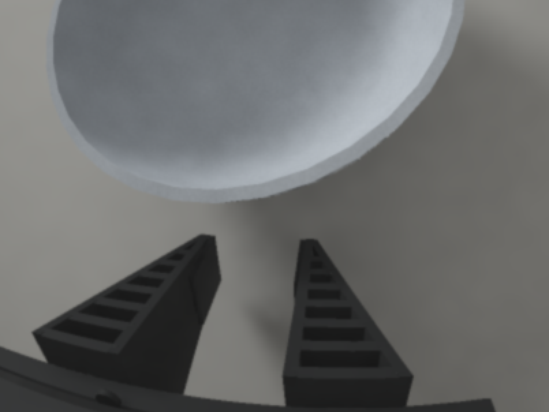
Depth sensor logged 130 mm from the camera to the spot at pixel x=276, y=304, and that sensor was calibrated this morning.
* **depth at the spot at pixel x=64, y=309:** 148 mm
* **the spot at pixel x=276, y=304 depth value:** 130 mm
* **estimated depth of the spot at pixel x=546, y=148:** 113 mm
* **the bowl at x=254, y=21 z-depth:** 135 mm
